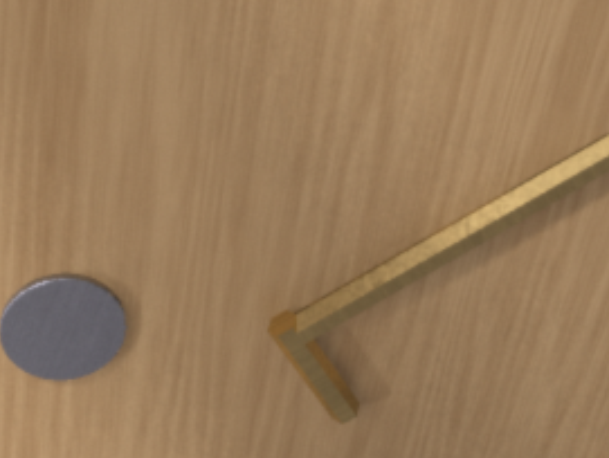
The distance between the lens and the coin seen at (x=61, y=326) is 17 centimeters.
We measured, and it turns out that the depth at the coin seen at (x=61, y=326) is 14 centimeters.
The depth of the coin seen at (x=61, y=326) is 14 centimeters.
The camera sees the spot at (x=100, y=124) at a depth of 13 centimeters.
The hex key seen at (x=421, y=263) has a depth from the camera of 15 centimeters.
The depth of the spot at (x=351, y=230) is 15 centimeters.
